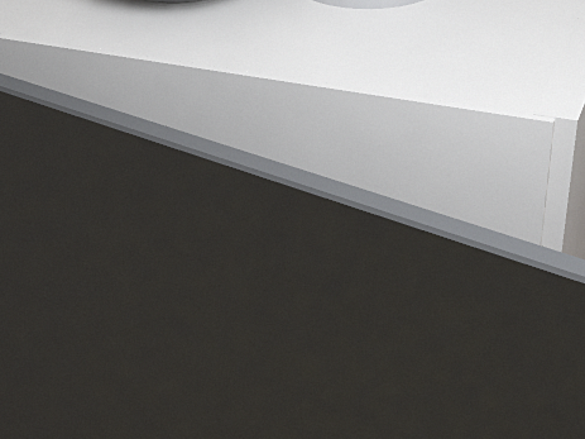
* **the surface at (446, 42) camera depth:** 53.1 cm
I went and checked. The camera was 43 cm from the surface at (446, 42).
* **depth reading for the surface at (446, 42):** 43 cm
